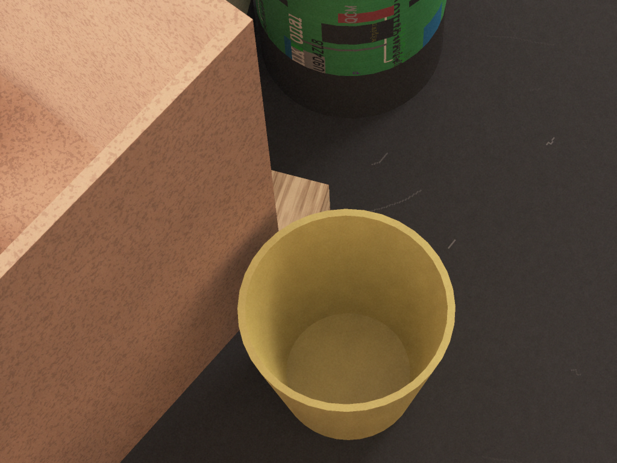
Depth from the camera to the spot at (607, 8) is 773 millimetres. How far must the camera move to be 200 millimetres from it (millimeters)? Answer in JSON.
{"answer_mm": 573}

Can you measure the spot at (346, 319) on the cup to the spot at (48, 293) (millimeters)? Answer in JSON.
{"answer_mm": 213}

